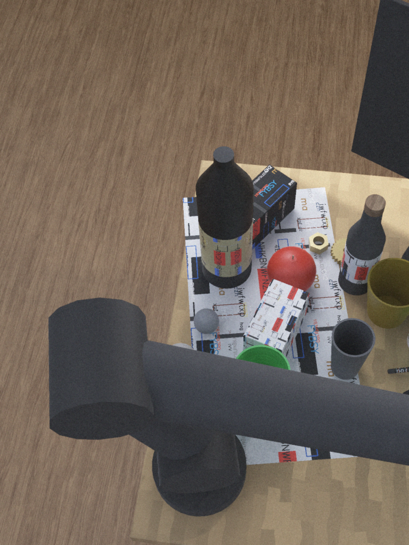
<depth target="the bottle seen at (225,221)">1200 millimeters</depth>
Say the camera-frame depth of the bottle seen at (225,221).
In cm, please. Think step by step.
Depth ~ 120.0 cm (as stated)
So the depth is 120.0 cm.
